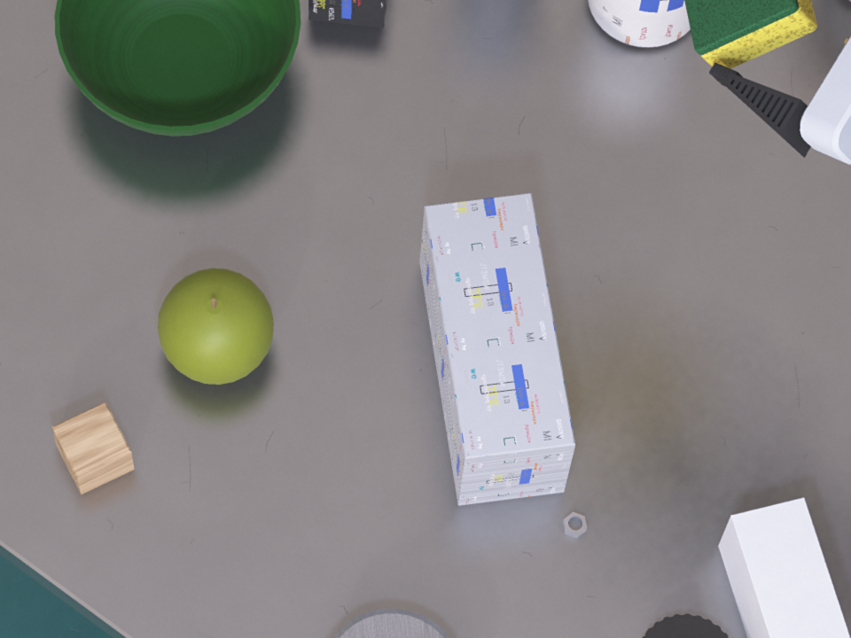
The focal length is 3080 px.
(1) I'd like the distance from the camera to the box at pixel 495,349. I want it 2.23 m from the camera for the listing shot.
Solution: 1.8 m
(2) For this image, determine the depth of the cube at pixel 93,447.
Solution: 1.84 m
